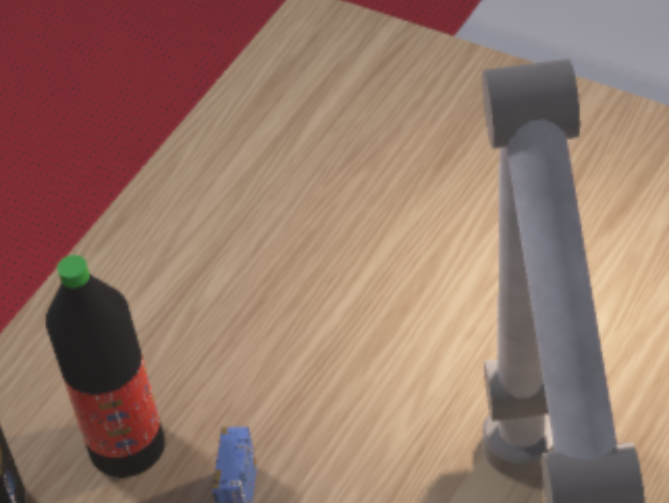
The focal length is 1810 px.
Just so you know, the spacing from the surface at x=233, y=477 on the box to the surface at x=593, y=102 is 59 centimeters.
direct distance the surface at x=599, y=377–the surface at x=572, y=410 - 3 centimeters
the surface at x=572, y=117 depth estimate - 116 centimeters
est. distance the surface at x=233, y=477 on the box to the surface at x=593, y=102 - 59 centimeters
